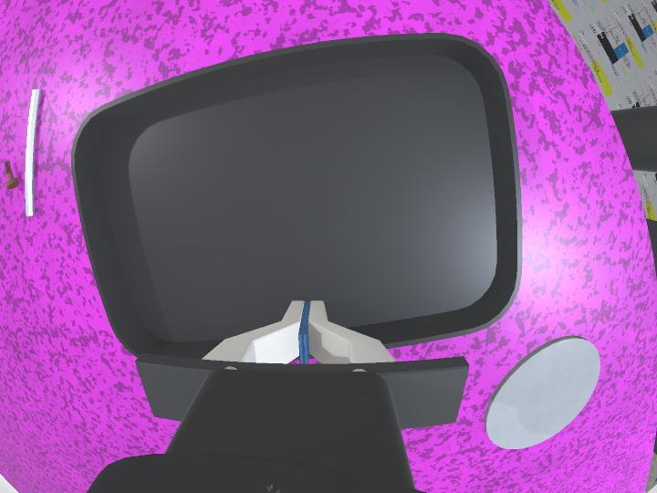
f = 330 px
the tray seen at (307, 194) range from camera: 139mm
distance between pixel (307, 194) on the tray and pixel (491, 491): 275mm
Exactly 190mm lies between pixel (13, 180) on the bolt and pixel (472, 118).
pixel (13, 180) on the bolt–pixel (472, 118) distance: 190mm
